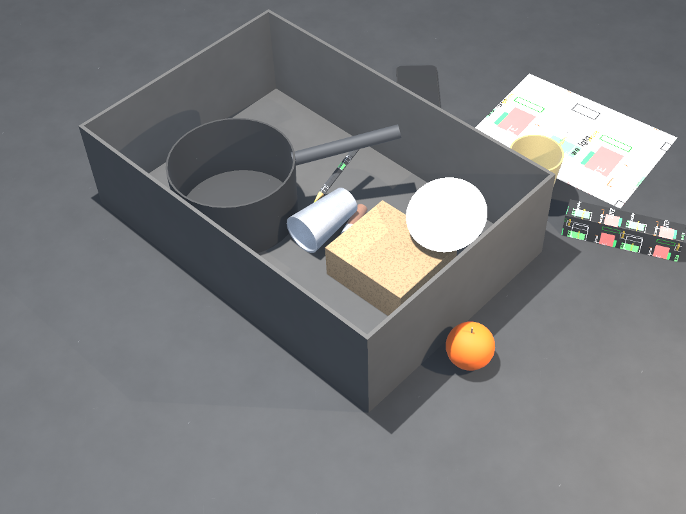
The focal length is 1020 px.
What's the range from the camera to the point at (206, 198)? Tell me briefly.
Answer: Around 169 cm.
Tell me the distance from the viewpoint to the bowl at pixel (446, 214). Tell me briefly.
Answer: Roughly 154 cm.
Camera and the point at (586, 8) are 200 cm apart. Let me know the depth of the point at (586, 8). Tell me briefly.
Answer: 200 cm, as you mentioned.
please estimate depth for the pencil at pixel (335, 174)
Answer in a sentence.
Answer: That's 161 cm.
